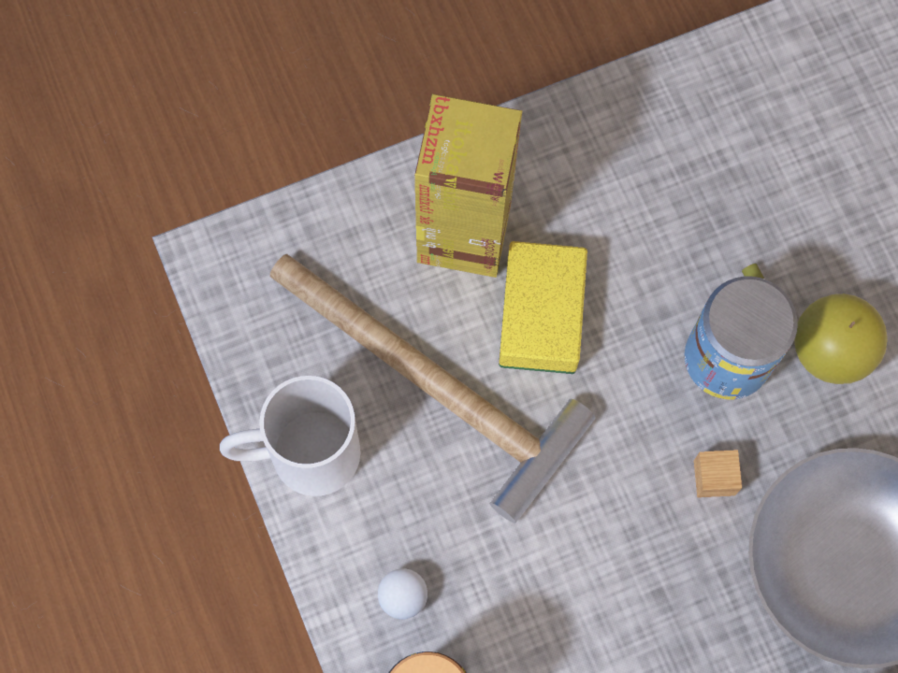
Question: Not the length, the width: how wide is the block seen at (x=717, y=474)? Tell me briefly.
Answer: 0.04 meters wide.

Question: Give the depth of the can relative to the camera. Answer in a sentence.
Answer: That's 1.29 meters.

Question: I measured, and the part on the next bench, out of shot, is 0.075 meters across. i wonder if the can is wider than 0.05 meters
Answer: yes

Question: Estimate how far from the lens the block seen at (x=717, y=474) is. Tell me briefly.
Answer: 1.34 meters, roughly.

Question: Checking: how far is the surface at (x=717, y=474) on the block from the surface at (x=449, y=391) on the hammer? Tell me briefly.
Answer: Roughly 0.23 meters in a straight line.

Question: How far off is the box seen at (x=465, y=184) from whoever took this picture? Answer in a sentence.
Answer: Its depth is about 1.23 meters.

